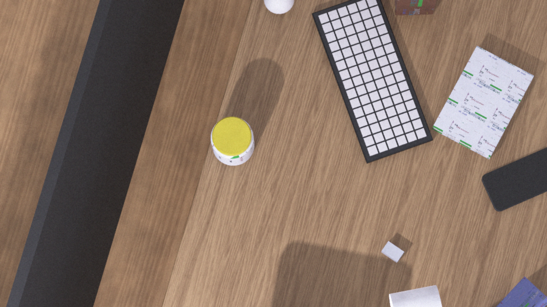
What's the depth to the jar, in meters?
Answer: about 3.91 meters
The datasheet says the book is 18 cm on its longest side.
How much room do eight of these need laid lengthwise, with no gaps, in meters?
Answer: 1.44 meters
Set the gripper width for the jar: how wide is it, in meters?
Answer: about 0.08 meters
